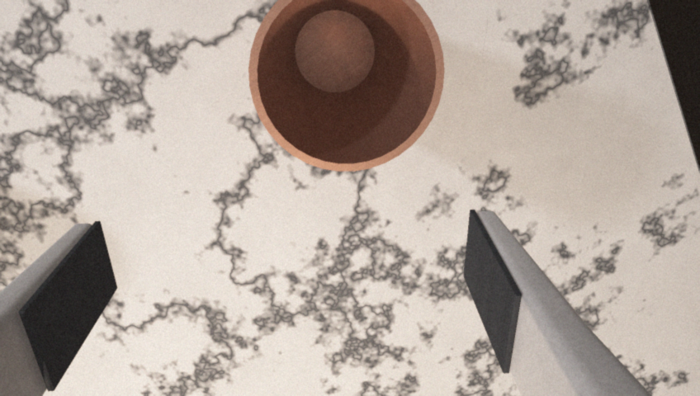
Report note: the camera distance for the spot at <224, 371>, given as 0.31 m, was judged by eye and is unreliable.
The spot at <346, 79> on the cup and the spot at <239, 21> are 0.06 m apart.
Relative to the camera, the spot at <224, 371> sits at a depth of 0.35 m.
